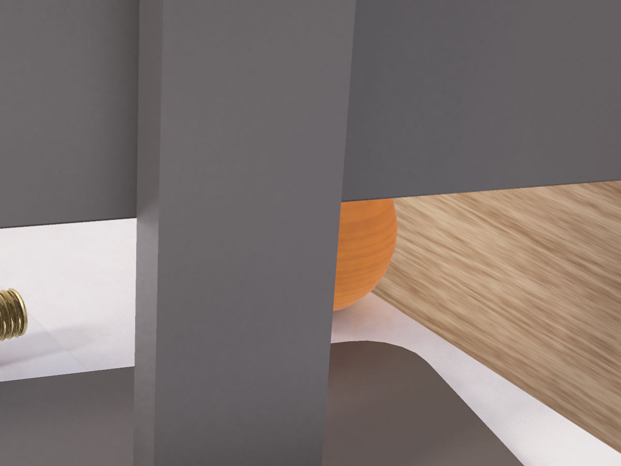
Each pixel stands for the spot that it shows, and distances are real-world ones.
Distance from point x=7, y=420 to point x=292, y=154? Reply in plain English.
Measured in 3D, the distance from point x=292, y=154 to point x=7, y=420 is 16.5 centimeters.
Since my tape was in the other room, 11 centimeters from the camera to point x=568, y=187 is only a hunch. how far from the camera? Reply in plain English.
Measured from the camera, point x=568, y=187 is 86.4 centimeters away.
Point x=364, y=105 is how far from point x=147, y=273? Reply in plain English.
As the crow flies, point x=147, y=273 to point x=364, y=105 is 8.5 centimeters.
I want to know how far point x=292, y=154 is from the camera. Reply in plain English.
Point x=292, y=154 has a depth from the camera of 39.4 centimeters.
